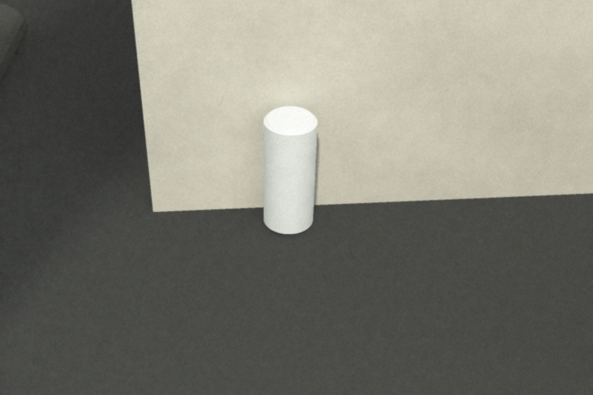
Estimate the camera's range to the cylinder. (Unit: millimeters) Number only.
268
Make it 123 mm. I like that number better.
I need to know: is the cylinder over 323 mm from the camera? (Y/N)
N
